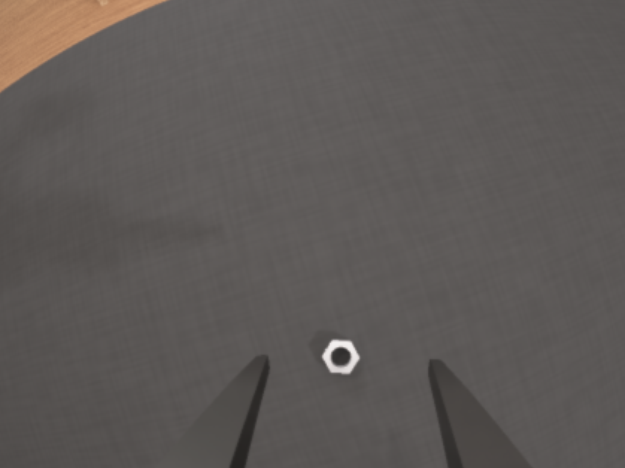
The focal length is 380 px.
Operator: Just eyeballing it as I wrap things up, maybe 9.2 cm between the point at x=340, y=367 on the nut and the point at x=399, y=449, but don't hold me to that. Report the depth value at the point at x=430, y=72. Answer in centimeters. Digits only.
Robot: 26.4
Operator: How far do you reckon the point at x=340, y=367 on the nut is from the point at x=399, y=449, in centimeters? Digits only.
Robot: 6.9
